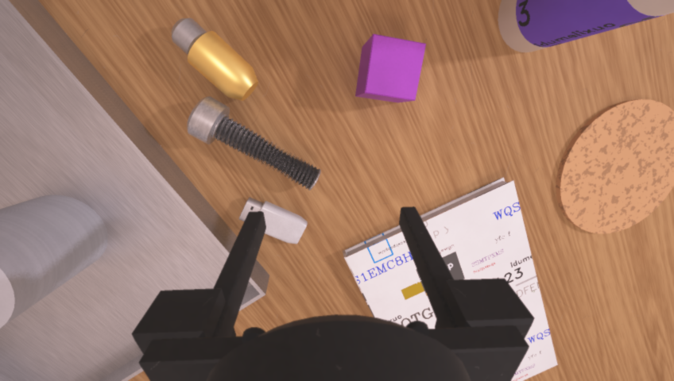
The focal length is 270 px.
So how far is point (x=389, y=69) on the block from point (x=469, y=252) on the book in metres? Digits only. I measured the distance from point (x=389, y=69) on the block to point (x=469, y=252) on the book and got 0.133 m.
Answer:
0.133
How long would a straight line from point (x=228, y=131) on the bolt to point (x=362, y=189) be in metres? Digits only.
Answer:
0.086
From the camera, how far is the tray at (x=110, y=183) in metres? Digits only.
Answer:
0.154
